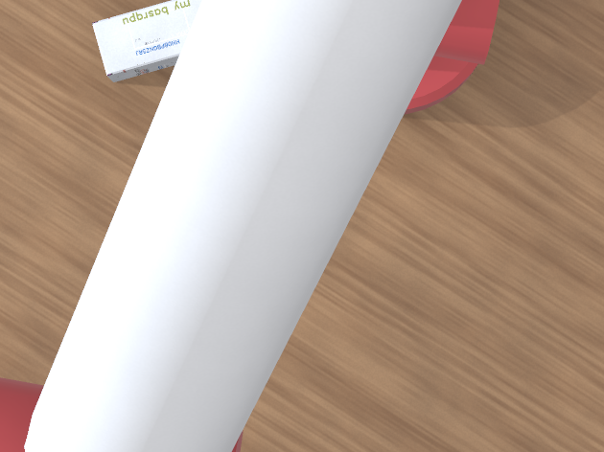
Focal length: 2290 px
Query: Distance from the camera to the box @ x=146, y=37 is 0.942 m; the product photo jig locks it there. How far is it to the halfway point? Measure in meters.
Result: That would be 0.471 m.
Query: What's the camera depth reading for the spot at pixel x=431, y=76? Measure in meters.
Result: Depth: 0.939 m.
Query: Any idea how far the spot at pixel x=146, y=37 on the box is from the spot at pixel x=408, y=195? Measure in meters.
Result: Straight line: 0.13 m.
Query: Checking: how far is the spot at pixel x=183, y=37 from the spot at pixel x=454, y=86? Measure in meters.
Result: It comes to 0.114 m.
